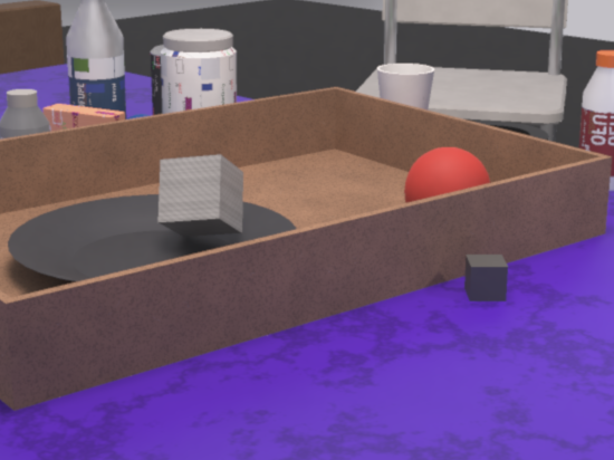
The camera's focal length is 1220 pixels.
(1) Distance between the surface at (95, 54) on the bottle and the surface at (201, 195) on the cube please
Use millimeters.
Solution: About 372 millimetres.
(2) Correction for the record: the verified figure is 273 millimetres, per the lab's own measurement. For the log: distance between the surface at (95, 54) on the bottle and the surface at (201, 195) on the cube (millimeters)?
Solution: 273 millimetres.
